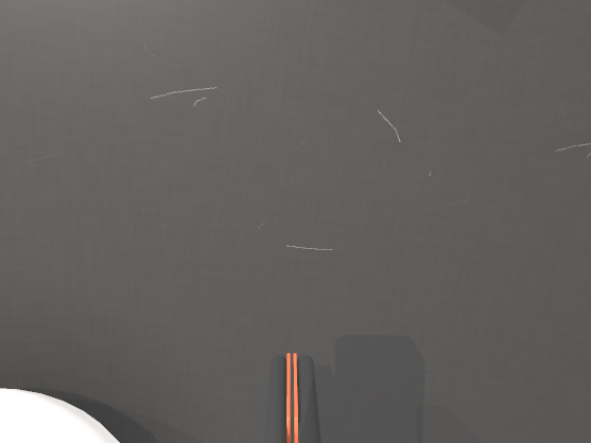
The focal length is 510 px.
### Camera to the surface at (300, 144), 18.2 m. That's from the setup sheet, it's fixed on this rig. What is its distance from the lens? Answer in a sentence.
About 18.2 cm, going by the photo. Is 18.2 m a typo?

